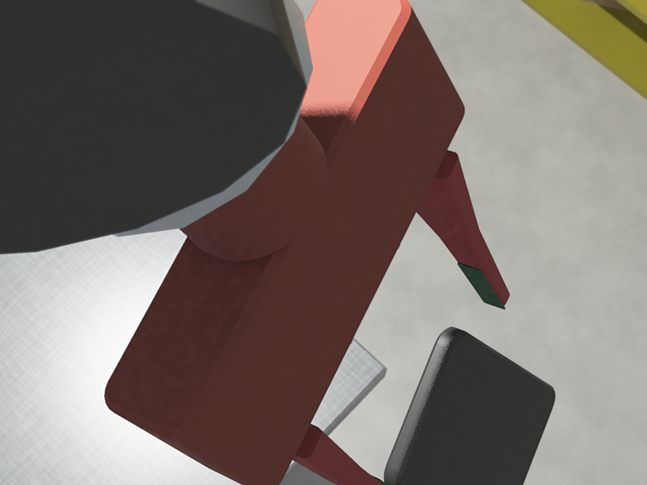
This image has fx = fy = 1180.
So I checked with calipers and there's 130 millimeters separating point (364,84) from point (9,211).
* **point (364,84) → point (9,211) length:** 130 millimeters.
